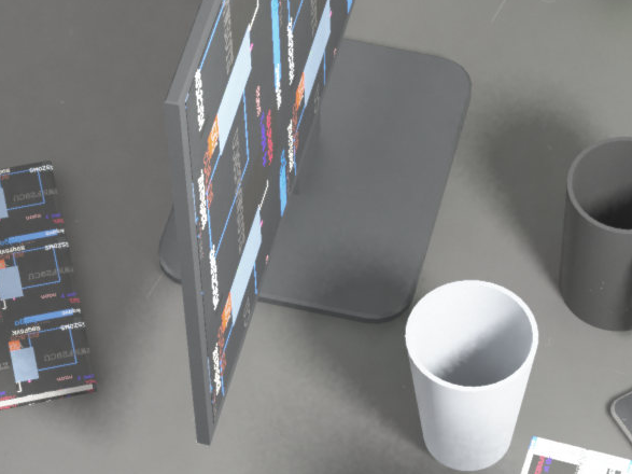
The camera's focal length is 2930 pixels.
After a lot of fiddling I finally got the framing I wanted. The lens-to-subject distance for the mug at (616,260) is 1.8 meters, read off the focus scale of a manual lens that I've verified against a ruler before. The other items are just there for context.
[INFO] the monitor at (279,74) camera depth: 1.71 meters
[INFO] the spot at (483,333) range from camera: 1.79 meters
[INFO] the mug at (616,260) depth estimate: 1.8 meters
